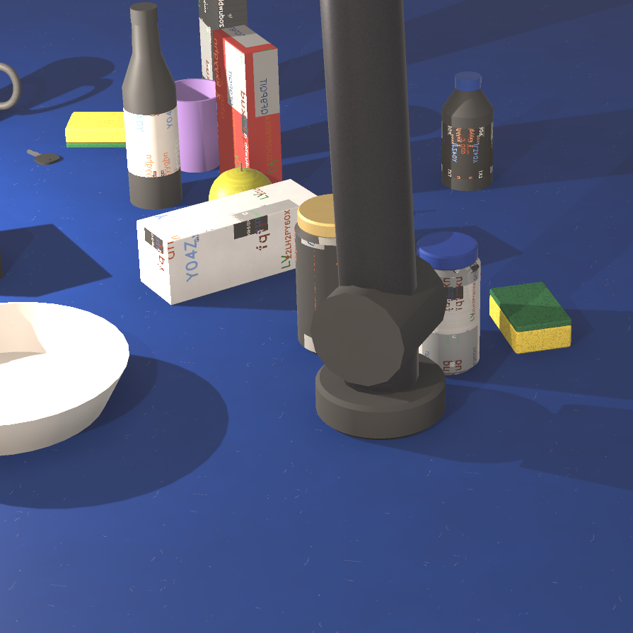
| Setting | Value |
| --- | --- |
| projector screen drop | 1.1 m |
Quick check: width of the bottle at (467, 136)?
Roughly 0.06 m.
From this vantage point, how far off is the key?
The key sits about 2.39 m away.
